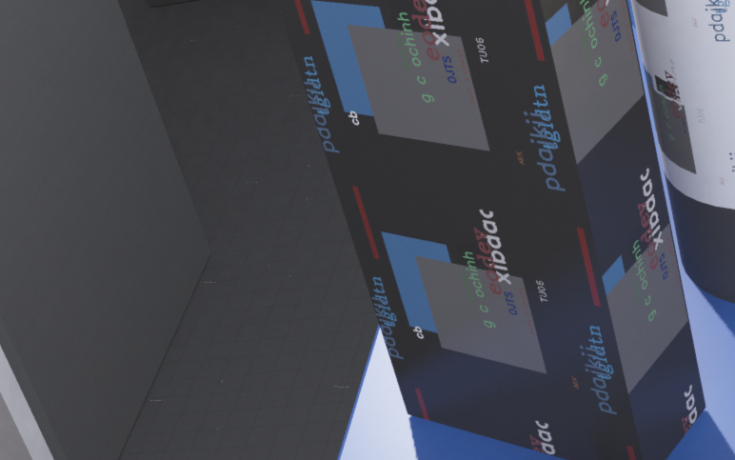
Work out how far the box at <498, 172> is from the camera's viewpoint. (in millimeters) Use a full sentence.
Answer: Seen from the camera, the box at <498, 172> lies at a depth of 486 mm.
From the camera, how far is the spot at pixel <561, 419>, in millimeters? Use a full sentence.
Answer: The z-distance from the camera to the spot at pixel <561, 419> is 534 mm.
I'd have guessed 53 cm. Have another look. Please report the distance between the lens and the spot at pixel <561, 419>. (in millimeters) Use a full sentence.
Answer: Measured from the camera, the spot at pixel <561, 419> is 534 mm away.
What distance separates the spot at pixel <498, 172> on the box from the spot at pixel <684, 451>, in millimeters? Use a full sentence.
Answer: In the real scene, the spot at pixel <498, 172> on the box and the spot at pixel <684, 451> are separated by 115 mm, point to point.
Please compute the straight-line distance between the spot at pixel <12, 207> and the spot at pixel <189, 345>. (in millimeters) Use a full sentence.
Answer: The 3D distance between the spot at pixel <12, 207> and the spot at pixel <189, 345> comes to 391 mm.
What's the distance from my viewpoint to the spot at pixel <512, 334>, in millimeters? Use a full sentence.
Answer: Seen from the camera, the spot at pixel <512, 334> lies at a depth of 524 mm.
